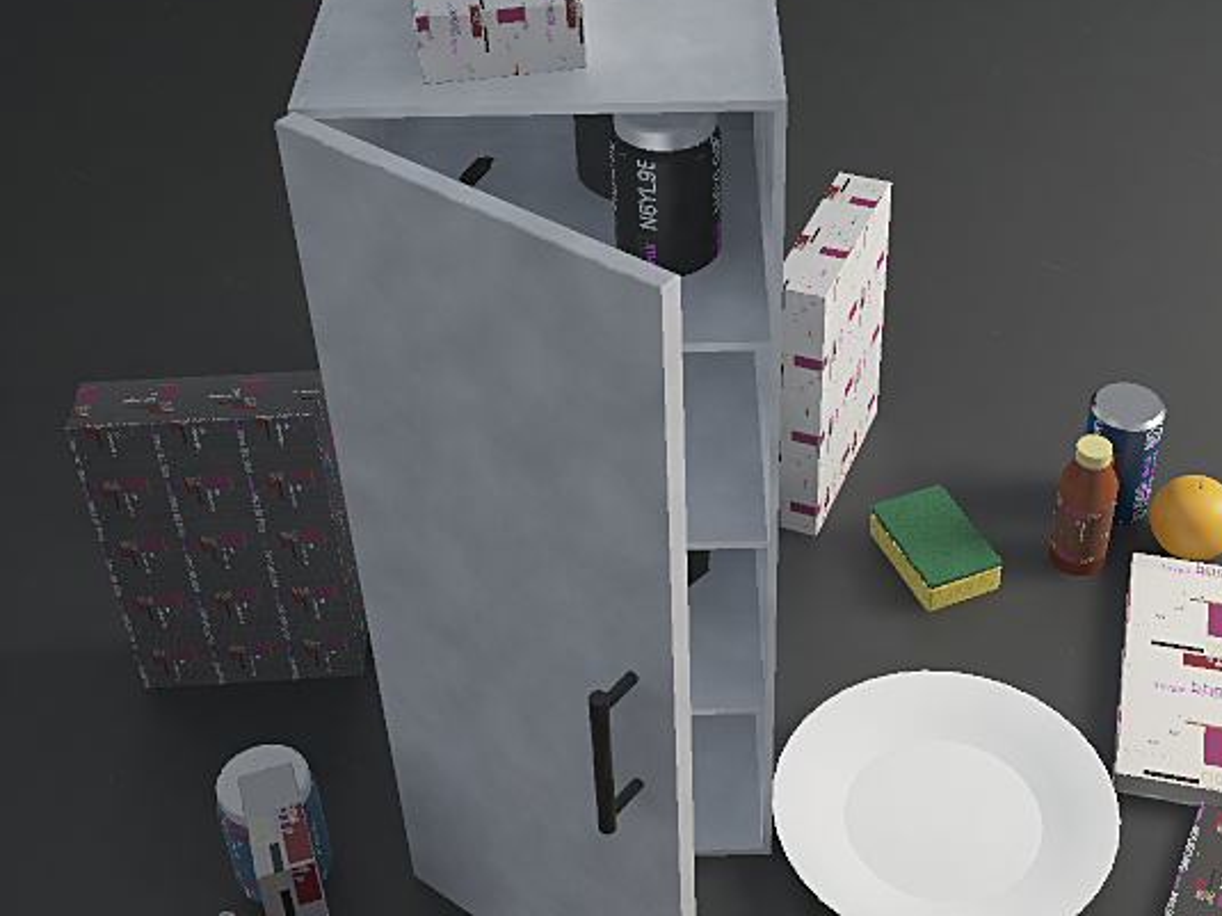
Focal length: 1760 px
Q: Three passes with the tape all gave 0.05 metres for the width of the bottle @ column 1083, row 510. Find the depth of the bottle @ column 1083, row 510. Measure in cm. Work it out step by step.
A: Real span ≈ 5.0 cm, as given
Edge pixels: (1056, 500), (1112, 510)
Span in pixels = √((1112 − 1056)² + (510 − 500)²) = 57 px
Depth = focal length × real span ÷ span in pixels = 1760 × 5.0 ÷ 57 = 154.4 cm
